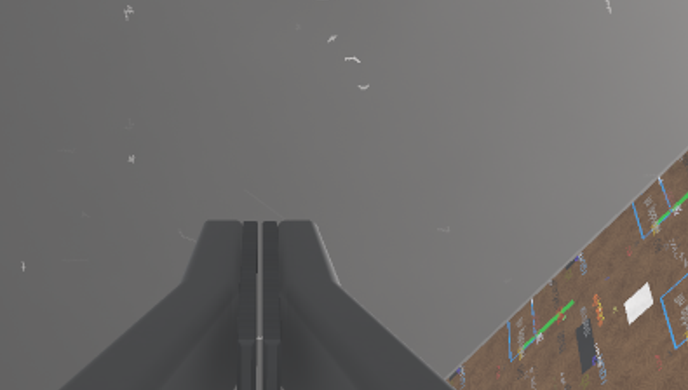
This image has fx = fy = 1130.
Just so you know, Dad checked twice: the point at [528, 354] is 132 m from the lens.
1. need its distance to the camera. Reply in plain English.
I think there's been a mix-up: it looks like 132 centimetres, not 132 m.
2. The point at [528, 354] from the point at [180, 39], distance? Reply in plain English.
Roughly 97.3 centimetres in a straight line.
